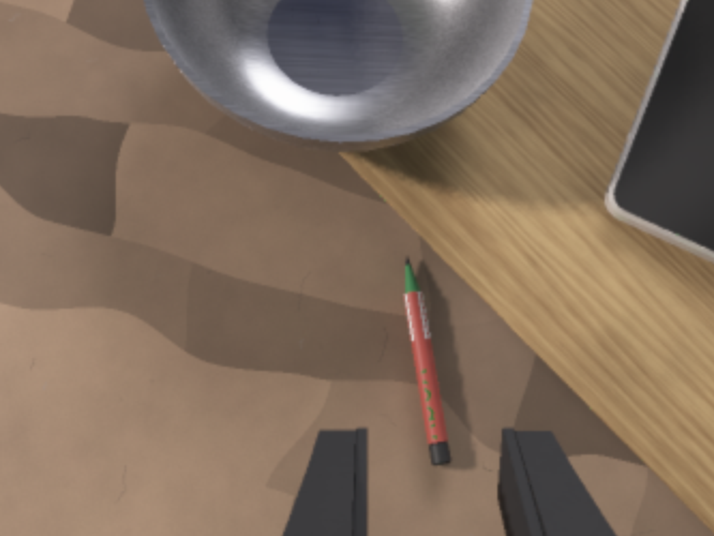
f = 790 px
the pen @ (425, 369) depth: 33.3cm
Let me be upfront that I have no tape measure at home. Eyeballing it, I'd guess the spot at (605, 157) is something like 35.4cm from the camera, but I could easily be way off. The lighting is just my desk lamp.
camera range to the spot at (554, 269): 35.8cm
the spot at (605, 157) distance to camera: 37.6cm
